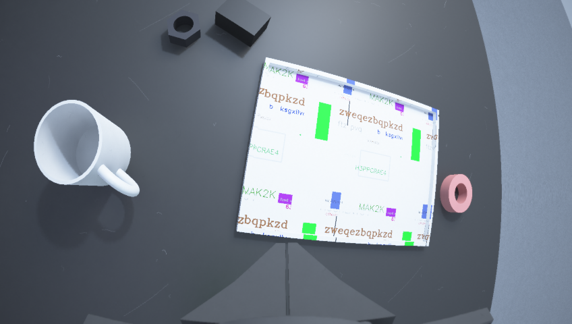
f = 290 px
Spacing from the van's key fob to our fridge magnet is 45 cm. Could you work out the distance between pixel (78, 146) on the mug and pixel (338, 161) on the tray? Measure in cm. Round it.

31 cm

